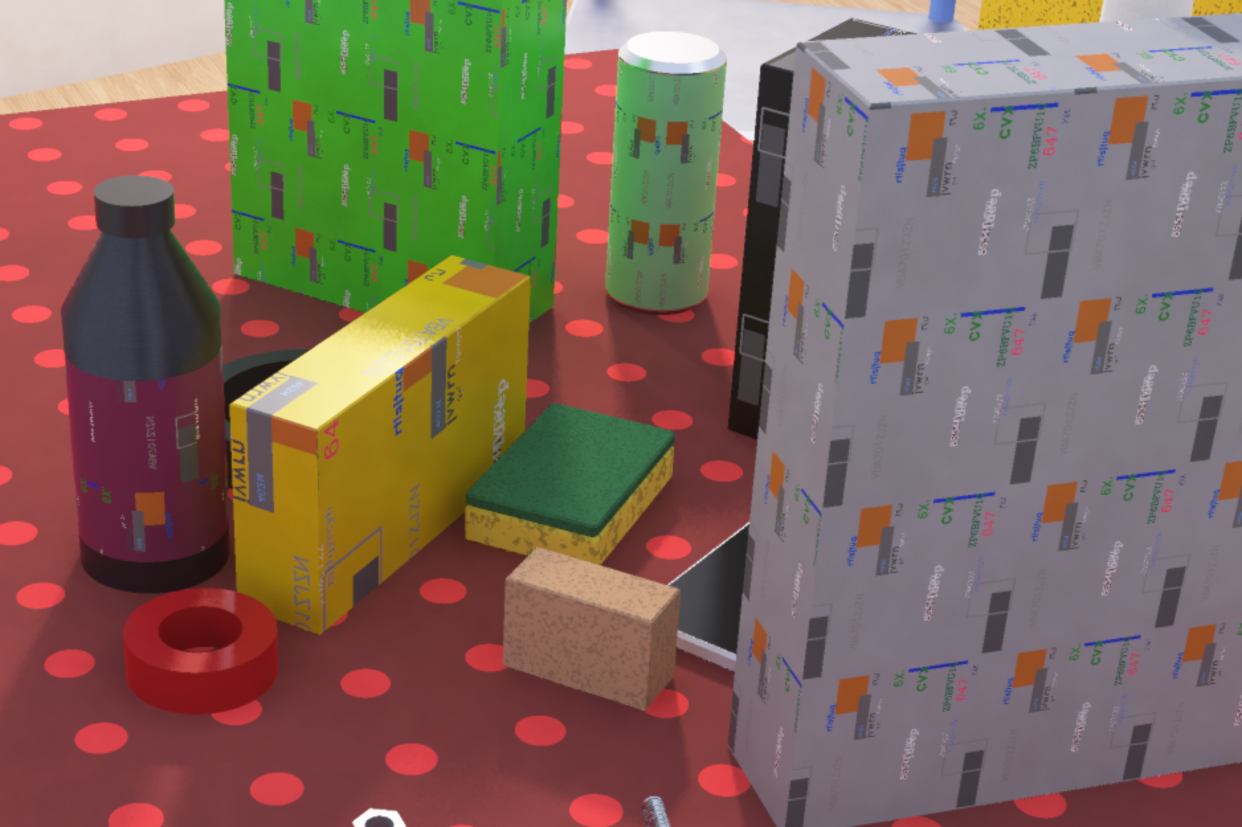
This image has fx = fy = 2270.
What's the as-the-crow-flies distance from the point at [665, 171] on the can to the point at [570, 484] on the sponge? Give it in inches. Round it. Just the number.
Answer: 9
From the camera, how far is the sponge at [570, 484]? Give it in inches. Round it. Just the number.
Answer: 38
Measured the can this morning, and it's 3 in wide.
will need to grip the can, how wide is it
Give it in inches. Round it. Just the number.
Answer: 3
